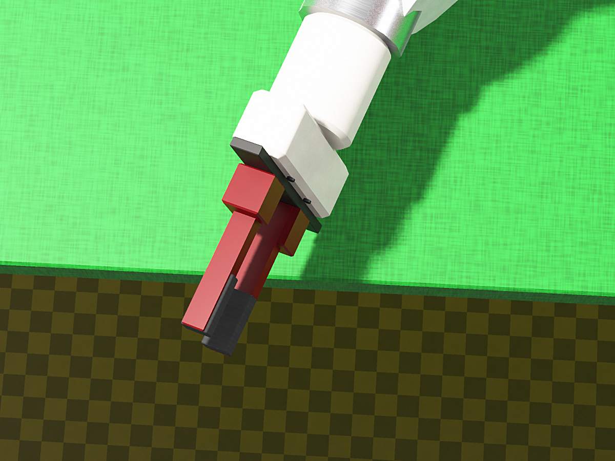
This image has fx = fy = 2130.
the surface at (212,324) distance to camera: 1166 millimetres
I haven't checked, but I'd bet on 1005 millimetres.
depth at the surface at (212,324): 1166 millimetres
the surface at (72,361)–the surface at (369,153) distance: 978 millimetres
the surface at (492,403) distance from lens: 2206 millimetres
